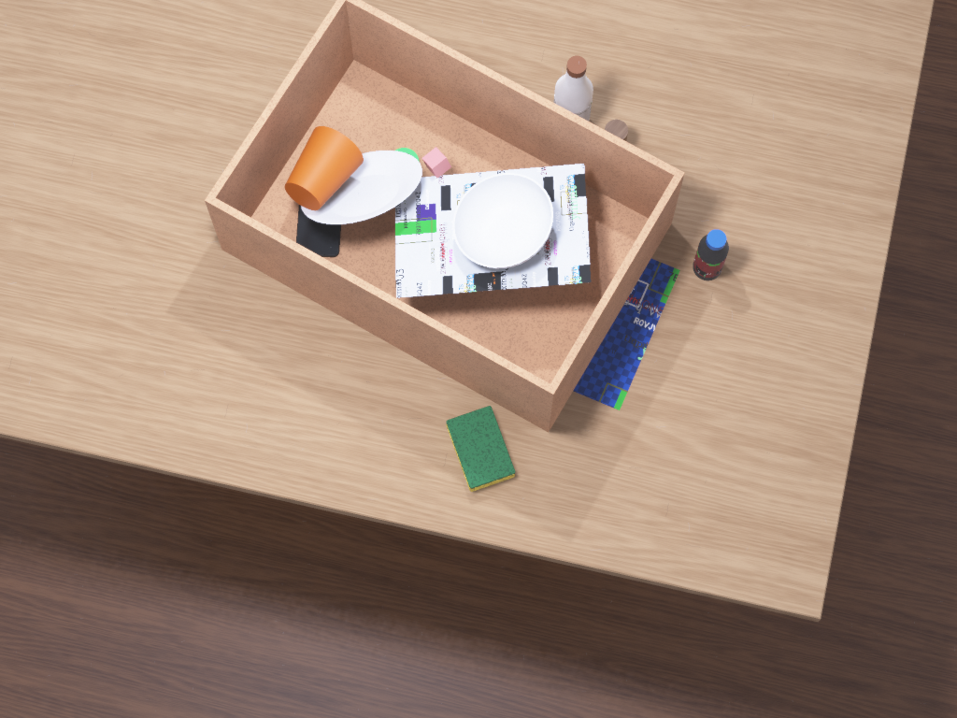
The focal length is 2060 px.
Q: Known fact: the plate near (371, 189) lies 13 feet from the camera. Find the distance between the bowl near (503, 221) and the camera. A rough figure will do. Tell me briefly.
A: The camera is 13 feet from the bowl near (503, 221).
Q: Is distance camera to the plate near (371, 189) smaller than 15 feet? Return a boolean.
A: True
